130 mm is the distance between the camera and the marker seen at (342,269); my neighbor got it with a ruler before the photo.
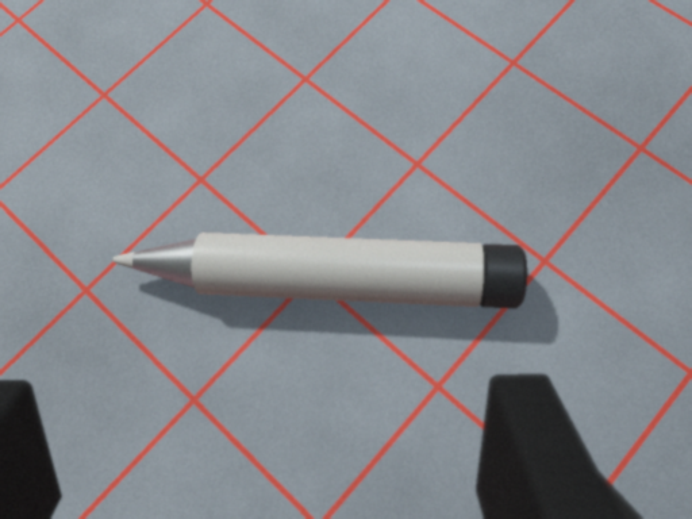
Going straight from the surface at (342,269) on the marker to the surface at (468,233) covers 35 mm.
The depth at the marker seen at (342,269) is 130 mm.
